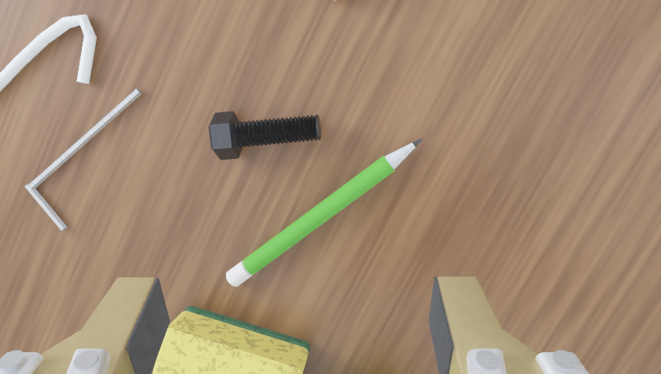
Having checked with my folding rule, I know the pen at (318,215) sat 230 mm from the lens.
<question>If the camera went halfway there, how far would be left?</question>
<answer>115 mm.</answer>
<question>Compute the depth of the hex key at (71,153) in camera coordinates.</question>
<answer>243 mm.</answer>
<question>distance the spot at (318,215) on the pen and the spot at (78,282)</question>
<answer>130 mm.</answer>
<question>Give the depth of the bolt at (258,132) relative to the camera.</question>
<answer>223 mm.</answer>
